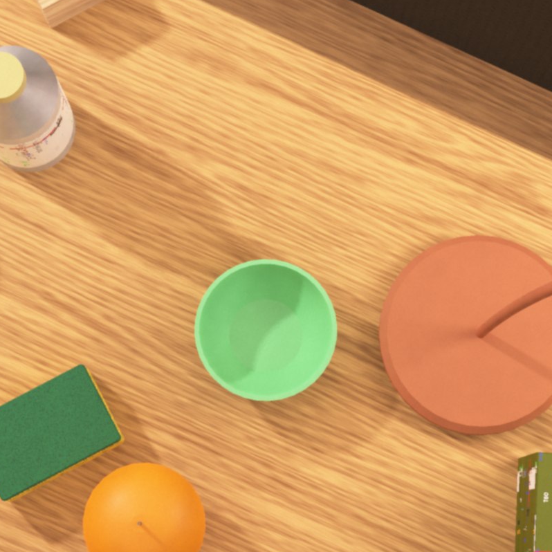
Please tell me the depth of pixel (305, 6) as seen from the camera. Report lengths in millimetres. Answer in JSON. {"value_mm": 2126}
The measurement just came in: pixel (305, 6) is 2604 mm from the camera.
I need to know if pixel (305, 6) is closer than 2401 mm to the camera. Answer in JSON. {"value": false}
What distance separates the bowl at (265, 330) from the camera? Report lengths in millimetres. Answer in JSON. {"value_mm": 1449}
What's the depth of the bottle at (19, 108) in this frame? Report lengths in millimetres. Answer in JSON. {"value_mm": 1334}
